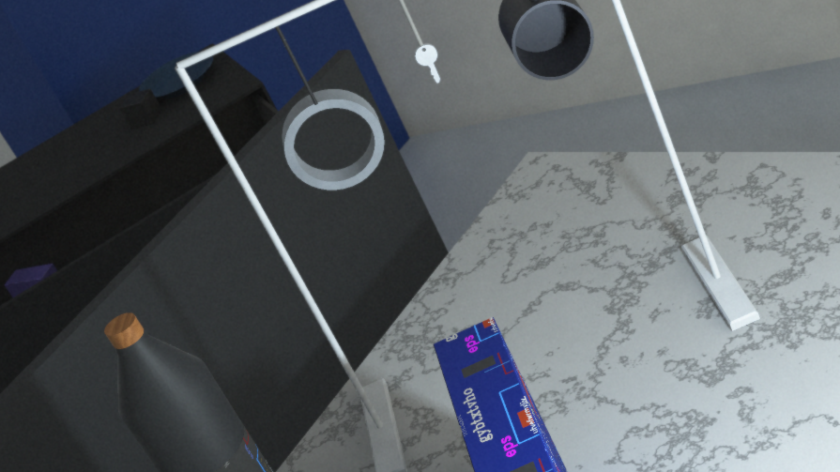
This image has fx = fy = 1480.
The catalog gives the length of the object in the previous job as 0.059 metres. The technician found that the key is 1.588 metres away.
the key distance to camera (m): 1.588
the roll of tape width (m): 0.11
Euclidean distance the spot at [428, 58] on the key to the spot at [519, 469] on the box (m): 0.486
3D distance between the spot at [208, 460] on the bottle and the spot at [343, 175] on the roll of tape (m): 0.345
